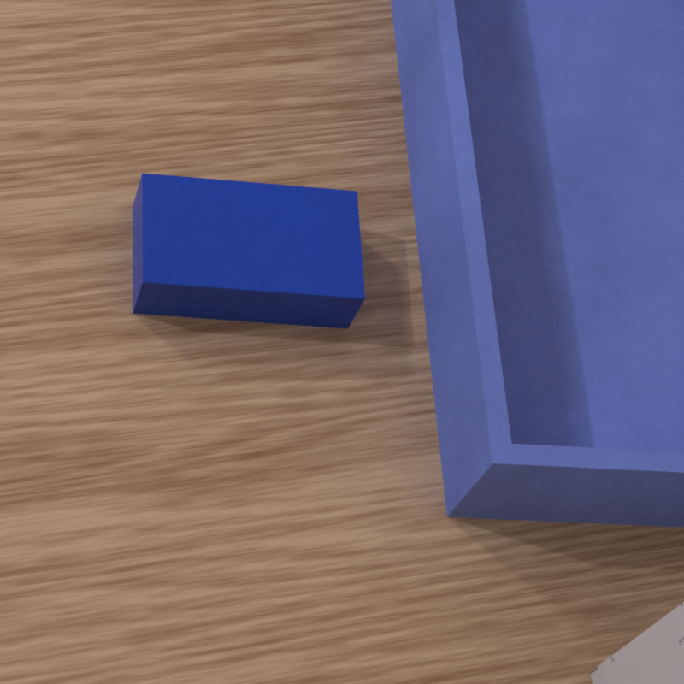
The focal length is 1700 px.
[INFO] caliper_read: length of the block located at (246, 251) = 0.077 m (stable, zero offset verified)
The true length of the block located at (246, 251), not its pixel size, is 0.077 m.
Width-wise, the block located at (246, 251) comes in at 0.047 m.
